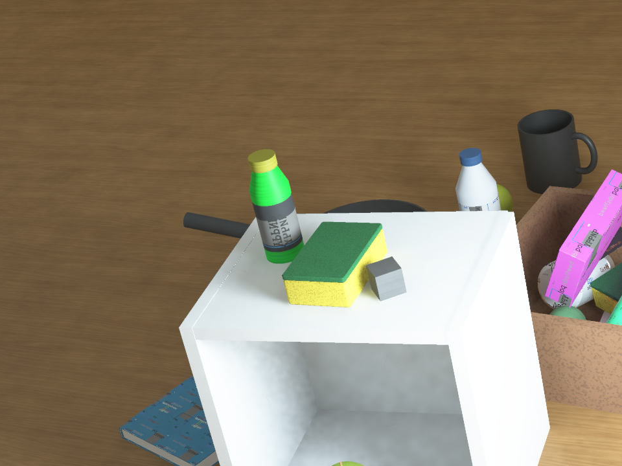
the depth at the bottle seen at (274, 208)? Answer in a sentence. The distance from the camera to the bottle seen at (274, 208) is 1.7 m.
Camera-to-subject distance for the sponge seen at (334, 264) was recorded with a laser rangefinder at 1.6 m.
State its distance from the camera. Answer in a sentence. The distance between the lens and the sponge seen at (334, 264) is 1.6 m.
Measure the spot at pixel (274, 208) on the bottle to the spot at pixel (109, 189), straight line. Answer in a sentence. A straight line from the spot at pixel (274, 208) on the bottle to the spot at pixel (109, 189) would be 1 m long.
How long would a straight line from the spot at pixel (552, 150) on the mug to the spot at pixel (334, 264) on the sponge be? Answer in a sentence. The 3D distance between the spot at pixel (552, 150) on the mug and the spot at pixel (334, 264) on the sponge comes to 0.8 m.
